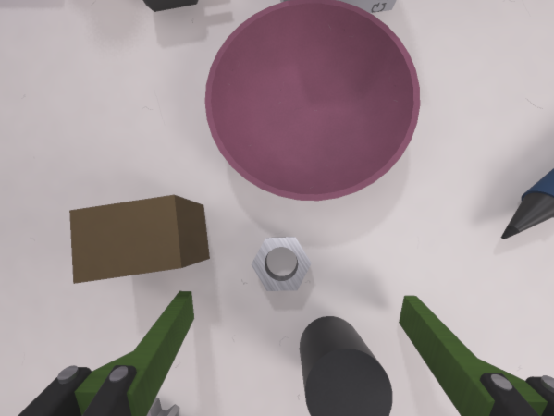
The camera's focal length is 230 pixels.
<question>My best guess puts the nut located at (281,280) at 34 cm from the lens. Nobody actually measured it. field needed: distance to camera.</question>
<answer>roughly 11.4 cm</answer>
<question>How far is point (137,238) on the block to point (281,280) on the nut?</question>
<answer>roughly 6.6 cm</answer>
